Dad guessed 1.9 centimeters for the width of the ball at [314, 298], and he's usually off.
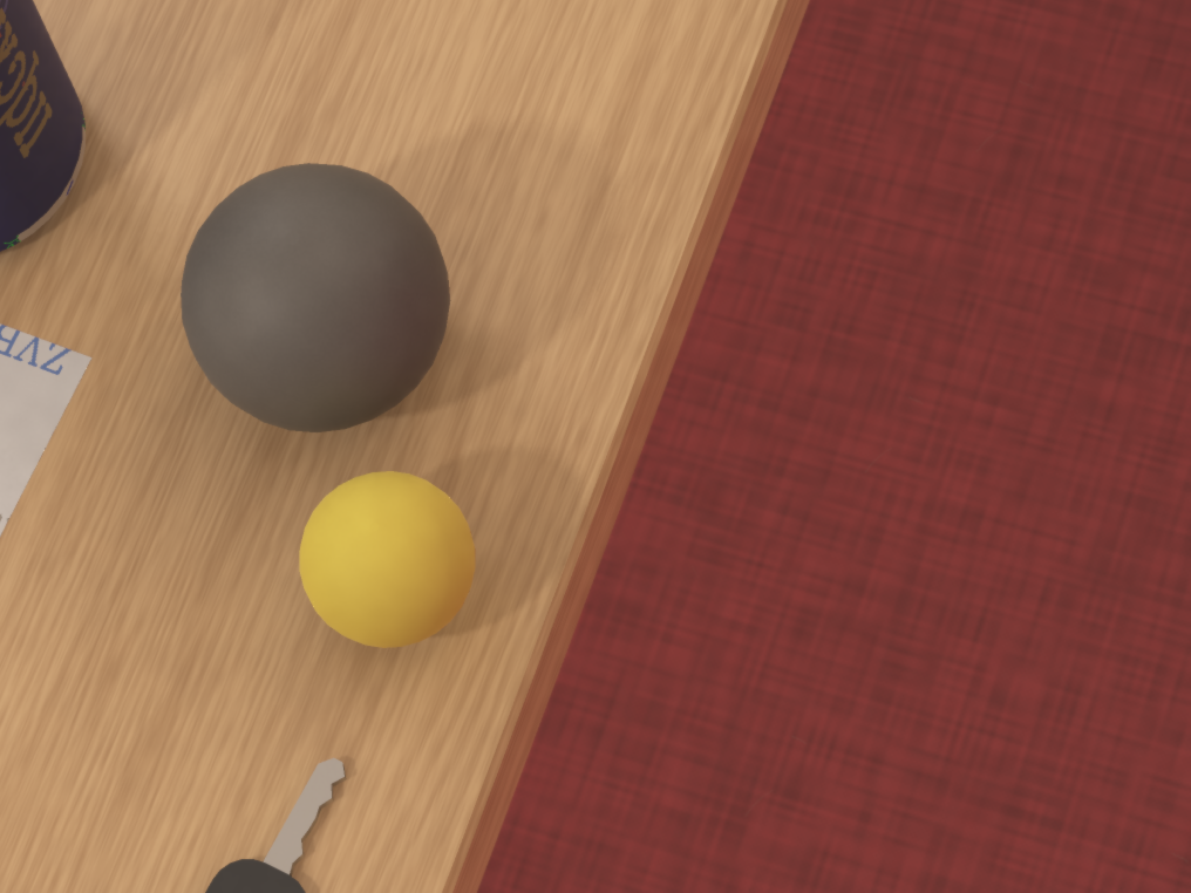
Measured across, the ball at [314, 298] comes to 6.5 centimeters.
